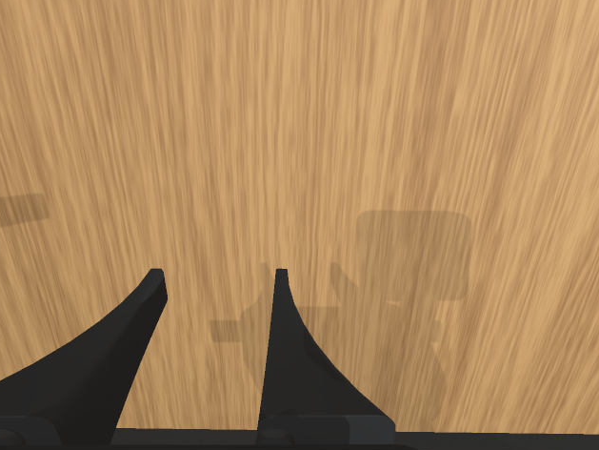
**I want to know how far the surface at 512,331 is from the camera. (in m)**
0.223

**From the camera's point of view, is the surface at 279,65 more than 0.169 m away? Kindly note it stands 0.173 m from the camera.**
yes

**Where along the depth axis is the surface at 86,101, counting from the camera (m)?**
0.18

